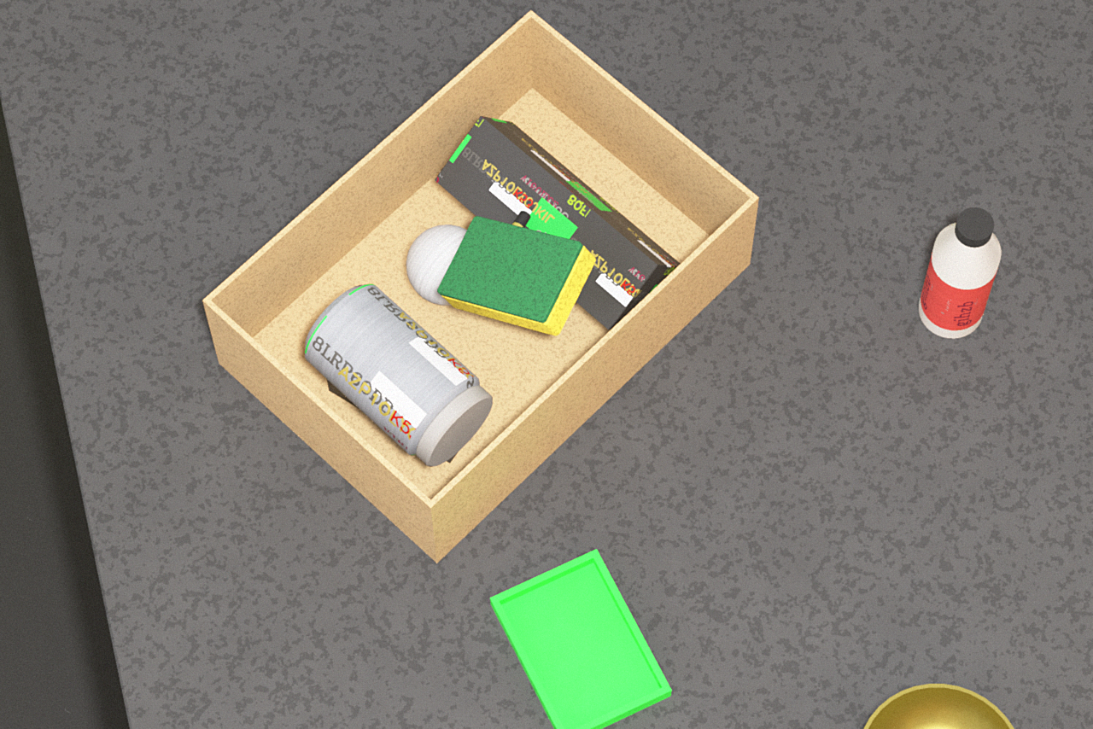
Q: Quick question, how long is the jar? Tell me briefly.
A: Probably 0.16 meters.
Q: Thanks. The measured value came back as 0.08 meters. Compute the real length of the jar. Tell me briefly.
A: Using the given value, 0.08 meters.
